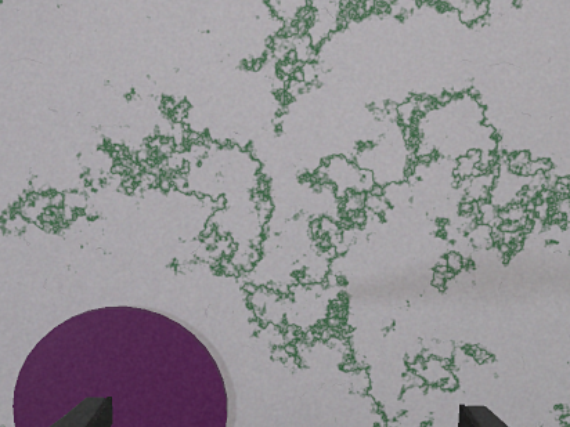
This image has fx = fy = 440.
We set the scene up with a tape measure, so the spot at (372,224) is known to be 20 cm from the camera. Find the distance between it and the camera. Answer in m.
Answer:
I'll go with the given 0.2 m.
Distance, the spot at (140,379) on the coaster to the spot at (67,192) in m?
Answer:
0.093 m
